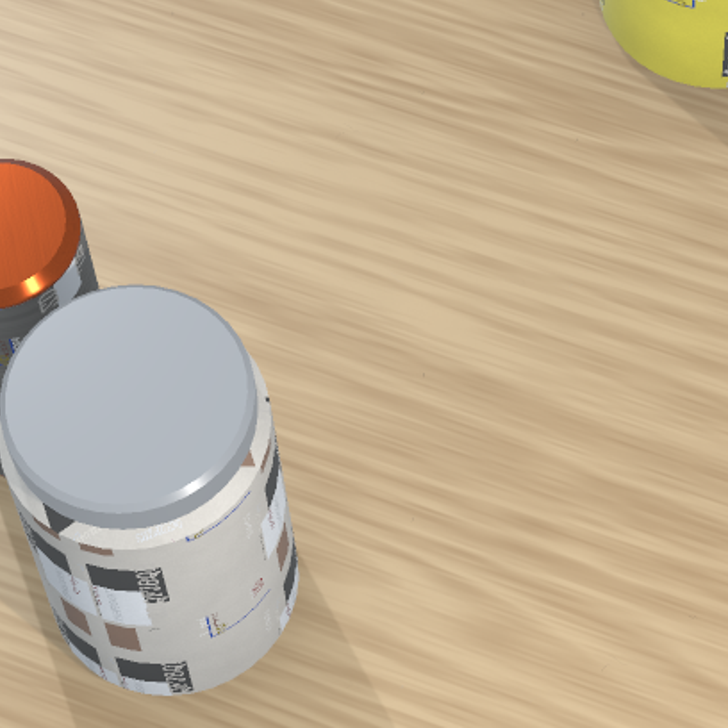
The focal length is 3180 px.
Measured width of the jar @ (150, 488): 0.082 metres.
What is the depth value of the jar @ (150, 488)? 0.958 metres.
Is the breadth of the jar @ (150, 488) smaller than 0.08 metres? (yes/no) No.
